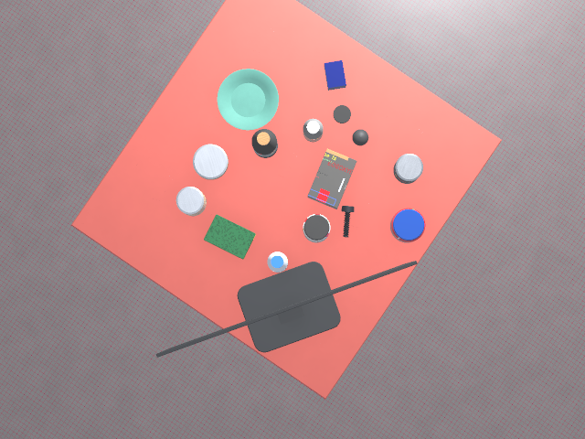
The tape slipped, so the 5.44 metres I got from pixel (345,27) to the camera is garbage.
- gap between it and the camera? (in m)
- 5.6 metres
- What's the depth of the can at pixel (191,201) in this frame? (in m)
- 4.66 metres
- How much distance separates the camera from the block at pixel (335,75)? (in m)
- 4.73 metres
